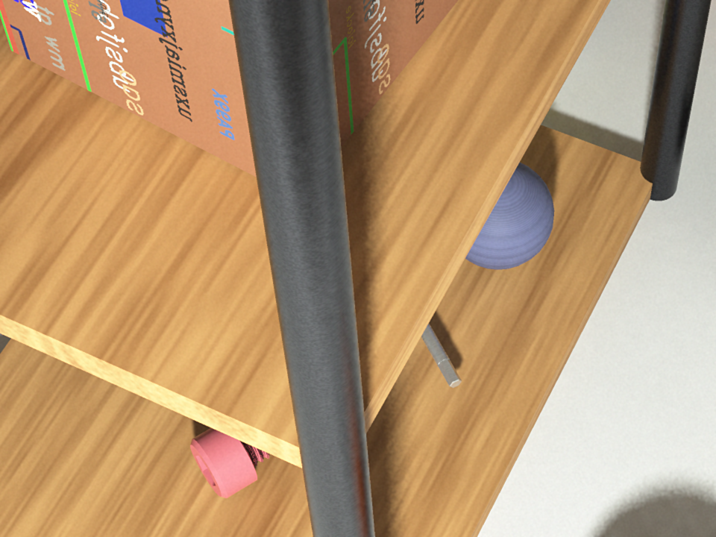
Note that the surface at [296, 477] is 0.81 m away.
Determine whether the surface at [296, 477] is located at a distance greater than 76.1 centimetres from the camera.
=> Yes.
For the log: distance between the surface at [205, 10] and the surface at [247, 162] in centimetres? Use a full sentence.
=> Measured in 3D, the distance from the surface at [205, 10] to the surface at [247, 162] is 7.2 centimetres.
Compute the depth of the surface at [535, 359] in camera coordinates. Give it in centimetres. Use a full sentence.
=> The distance between the lens and the surface at [535, 359] is 83.7 centimetres.
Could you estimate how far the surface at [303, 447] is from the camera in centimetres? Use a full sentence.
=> The z-distance from the camera to the surface at [303, 447] is 50.9 centimetres.
